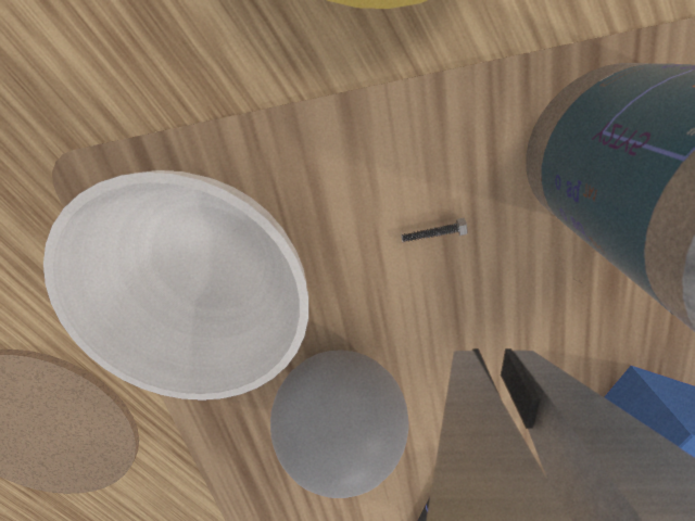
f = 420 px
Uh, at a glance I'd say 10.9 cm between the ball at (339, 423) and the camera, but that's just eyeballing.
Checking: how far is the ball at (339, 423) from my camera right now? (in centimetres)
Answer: 14.9 cm.
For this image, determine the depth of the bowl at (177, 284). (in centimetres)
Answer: 17.7 cm.
